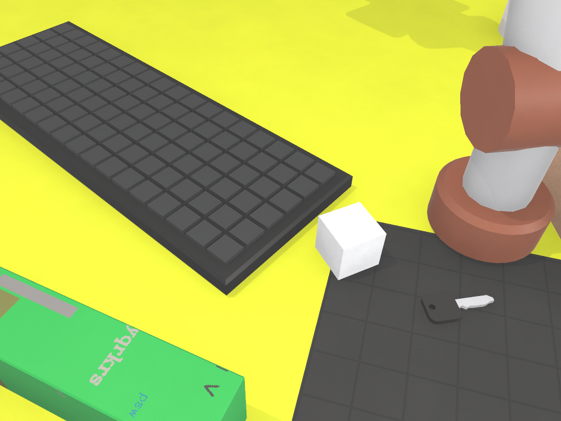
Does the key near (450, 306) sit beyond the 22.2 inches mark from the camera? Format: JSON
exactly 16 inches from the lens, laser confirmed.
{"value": false}
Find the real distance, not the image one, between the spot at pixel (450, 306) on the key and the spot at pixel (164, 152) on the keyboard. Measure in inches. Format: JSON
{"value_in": 11.9}
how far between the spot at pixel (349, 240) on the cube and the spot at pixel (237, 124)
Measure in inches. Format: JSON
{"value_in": 8.1}
